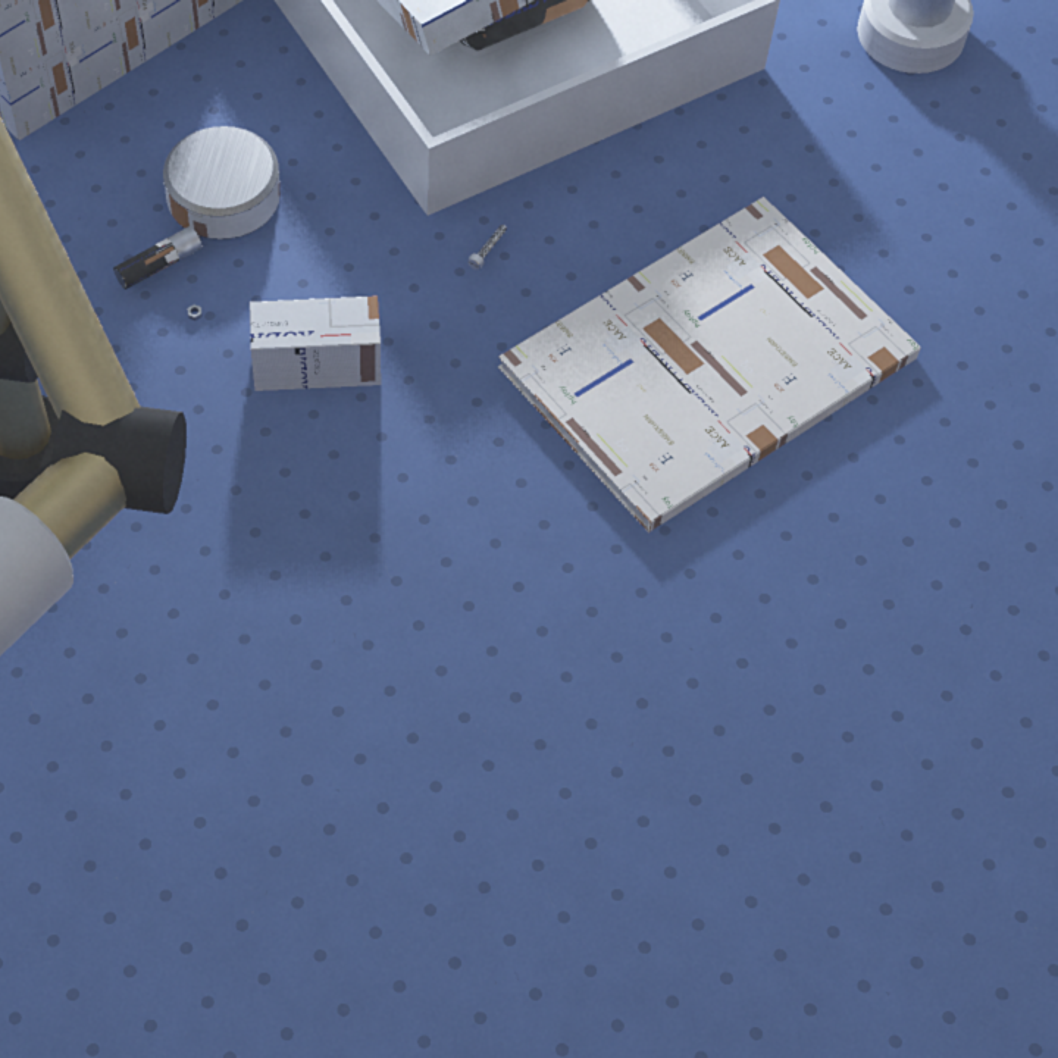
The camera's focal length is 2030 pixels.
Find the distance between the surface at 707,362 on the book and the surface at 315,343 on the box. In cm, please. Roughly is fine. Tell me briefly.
Roughly 28 cm.
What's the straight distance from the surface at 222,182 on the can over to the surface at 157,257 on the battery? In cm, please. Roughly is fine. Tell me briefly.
The distance is about 7 cm.
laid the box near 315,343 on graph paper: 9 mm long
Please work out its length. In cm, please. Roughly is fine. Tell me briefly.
About 9 cm, going by the photo. Is 9 mm a typo?
